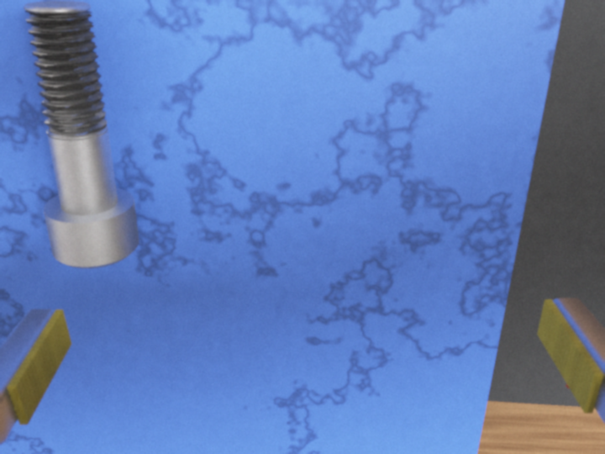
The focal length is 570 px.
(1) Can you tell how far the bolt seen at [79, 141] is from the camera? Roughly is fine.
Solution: 15cm
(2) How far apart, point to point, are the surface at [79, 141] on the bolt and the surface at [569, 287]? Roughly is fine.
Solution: 16cm
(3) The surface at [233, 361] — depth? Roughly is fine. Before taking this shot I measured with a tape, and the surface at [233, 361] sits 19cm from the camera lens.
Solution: 19cm
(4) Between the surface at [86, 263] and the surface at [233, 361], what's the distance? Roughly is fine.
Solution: 6cm
